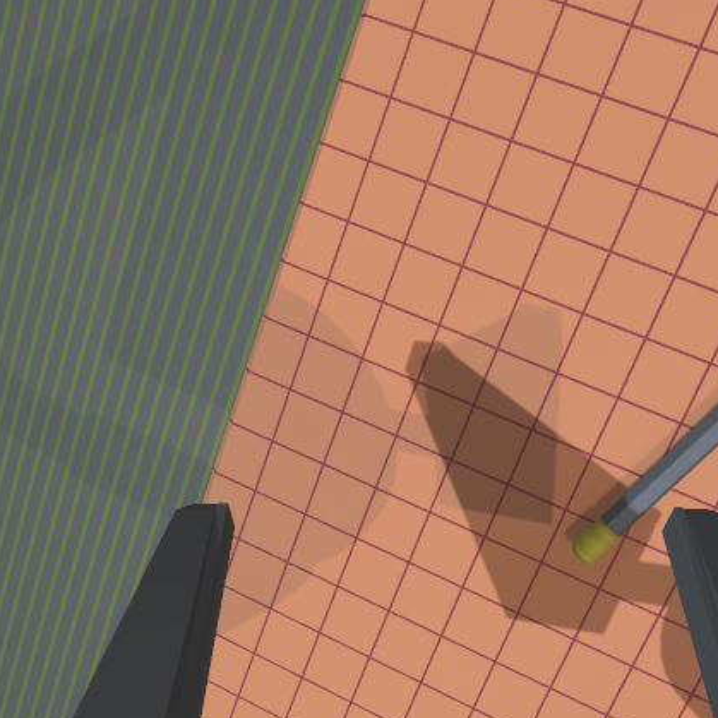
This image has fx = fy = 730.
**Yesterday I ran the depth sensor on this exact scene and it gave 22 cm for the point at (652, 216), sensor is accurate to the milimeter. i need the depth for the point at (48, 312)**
~163.5 cm.

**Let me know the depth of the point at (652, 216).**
22 cm.

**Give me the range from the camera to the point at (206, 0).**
~144.1 cm.

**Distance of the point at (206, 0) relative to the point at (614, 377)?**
~144.2 cm.

